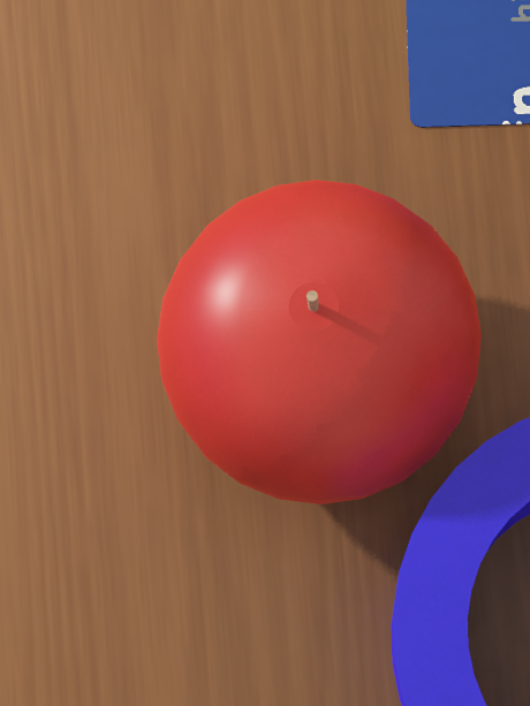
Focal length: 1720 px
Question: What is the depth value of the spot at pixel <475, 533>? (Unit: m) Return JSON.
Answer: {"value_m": 0.411}

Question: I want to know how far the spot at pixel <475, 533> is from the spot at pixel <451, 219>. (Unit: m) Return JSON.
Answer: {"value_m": 0.105}

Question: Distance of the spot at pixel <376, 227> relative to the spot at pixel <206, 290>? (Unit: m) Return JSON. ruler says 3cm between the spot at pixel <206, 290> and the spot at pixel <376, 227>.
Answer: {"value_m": 0.03}

